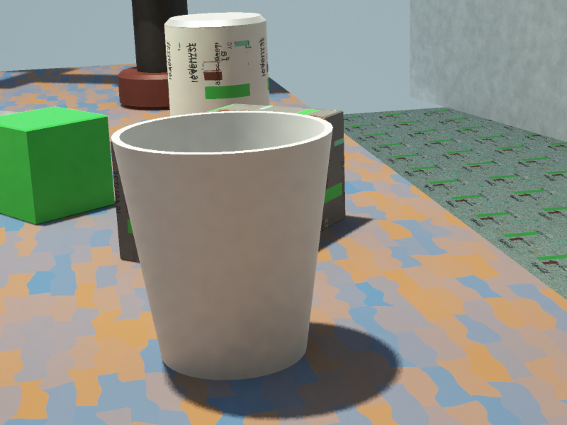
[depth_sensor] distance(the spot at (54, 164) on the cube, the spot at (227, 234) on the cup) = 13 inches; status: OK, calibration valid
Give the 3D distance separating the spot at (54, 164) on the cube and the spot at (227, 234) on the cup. 13 inches
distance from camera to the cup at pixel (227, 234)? approximately 17.3 inches
